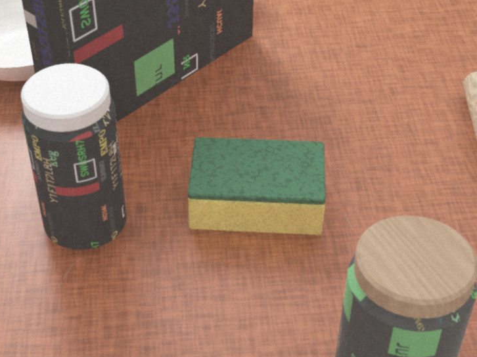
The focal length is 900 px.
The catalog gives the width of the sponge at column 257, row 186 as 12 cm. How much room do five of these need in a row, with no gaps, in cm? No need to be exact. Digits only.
60

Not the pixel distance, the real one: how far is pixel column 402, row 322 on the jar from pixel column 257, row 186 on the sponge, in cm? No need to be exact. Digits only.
27

